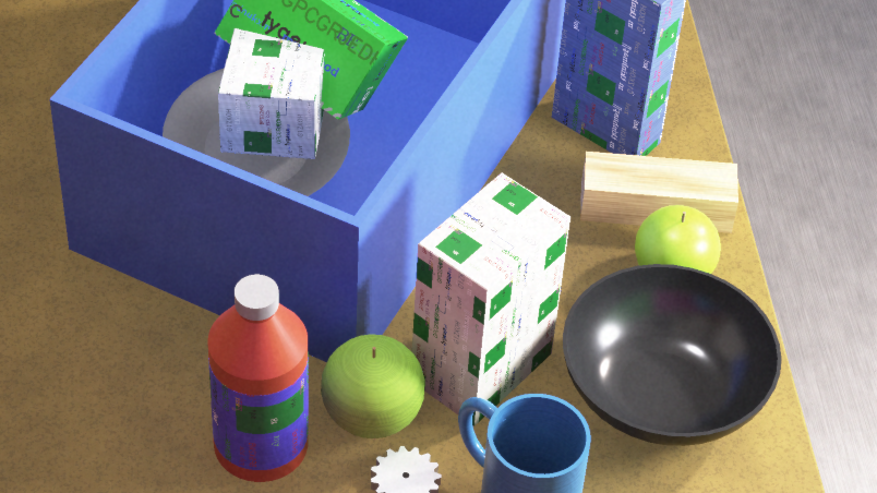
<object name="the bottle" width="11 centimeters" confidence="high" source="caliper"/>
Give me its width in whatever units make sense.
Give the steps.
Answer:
Actual span: about 11.0 cm, as given
There's nothing to calculate: the width is 11.0 cm.
